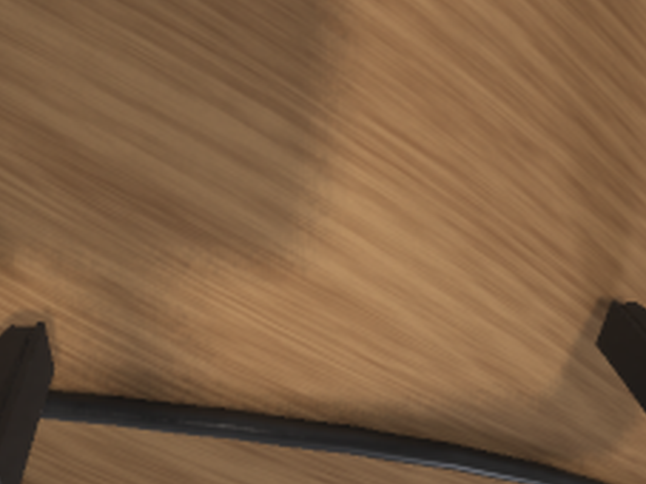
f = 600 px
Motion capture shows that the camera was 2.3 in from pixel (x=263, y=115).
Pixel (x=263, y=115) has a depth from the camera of 2.3 in.
